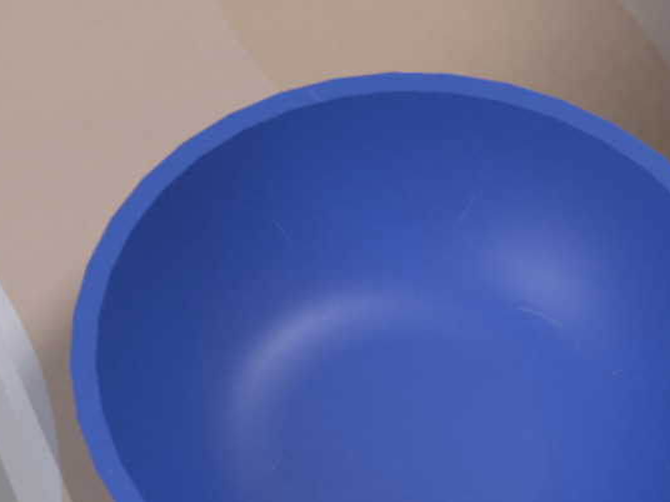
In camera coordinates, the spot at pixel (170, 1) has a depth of 40 cm.
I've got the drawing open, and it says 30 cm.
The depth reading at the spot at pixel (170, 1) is 30 cm.
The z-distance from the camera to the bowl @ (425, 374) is 27 cm.
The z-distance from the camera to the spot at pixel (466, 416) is 27 cm.
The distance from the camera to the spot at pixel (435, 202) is 28 cm.
